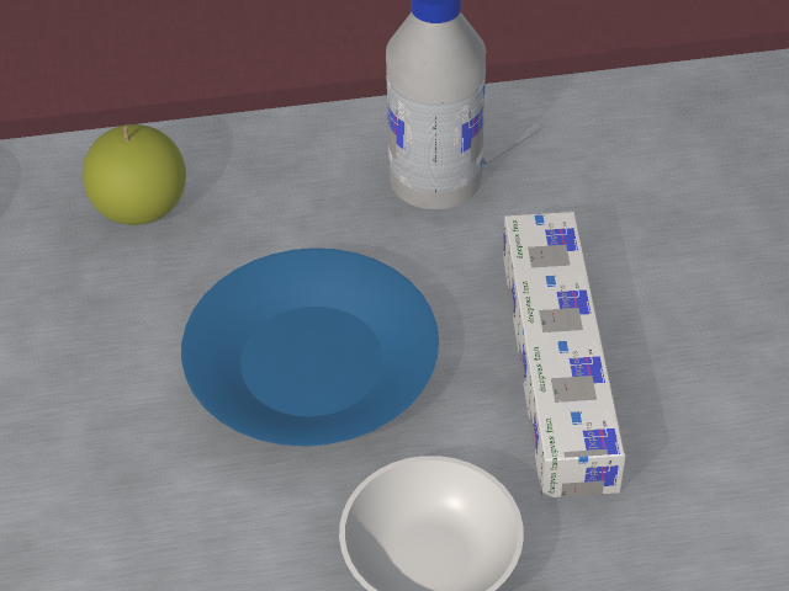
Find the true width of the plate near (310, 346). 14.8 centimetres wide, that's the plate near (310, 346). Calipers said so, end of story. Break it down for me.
Actual size ≈ 14.8 cm (given)
So the width is 14.8 cm.
